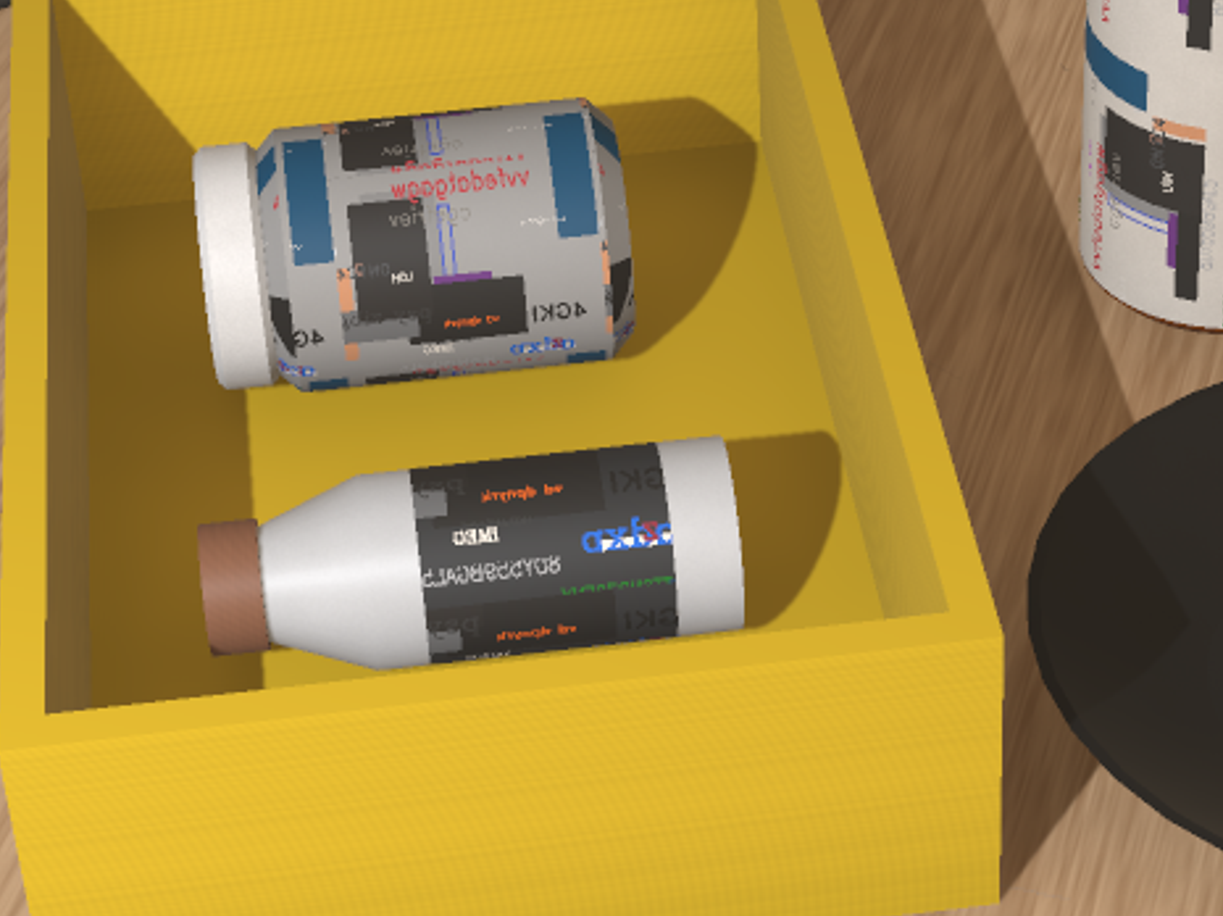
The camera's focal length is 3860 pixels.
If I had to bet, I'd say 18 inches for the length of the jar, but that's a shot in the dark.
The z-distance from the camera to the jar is 36 inches.
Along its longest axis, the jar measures 4 inches.
